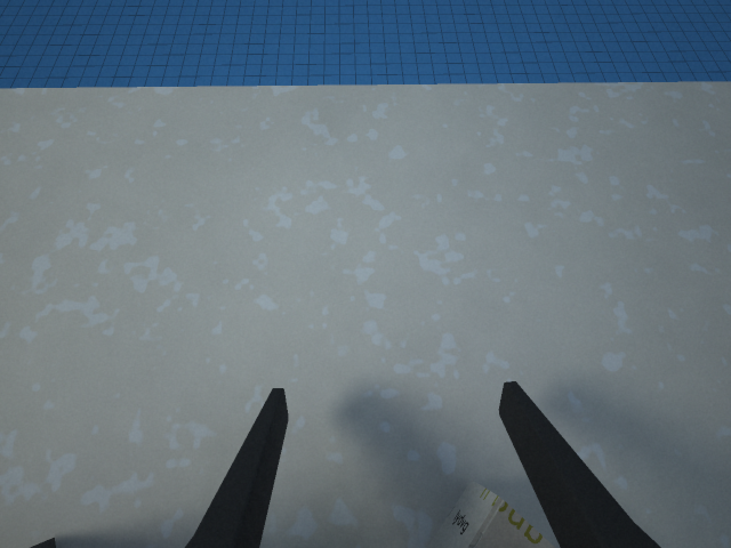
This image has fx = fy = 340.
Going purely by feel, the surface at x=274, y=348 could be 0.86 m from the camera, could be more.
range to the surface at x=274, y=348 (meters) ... 0.121
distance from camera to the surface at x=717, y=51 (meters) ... 1.298
